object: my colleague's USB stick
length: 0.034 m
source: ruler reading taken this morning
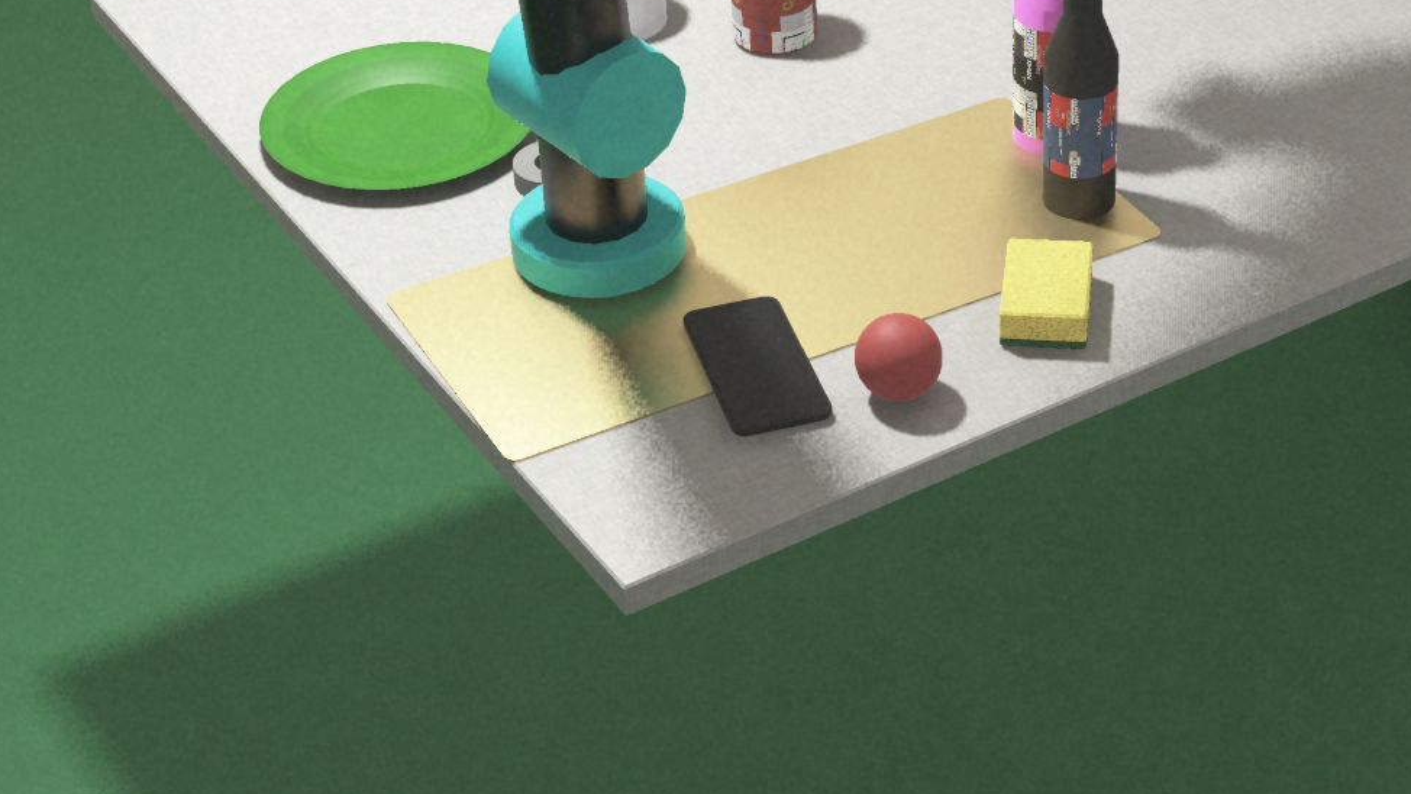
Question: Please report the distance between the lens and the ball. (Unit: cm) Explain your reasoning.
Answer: Actual size: about 6.5 cm
Edge pixels: (855, 357), (942, 357)
Apparent size = 942 - 855 = 87 px
Focal length: about 3160 px
Depth = focal length * actual size / apparent size = 3160 * 6.5 / 87 = 236.1 cm
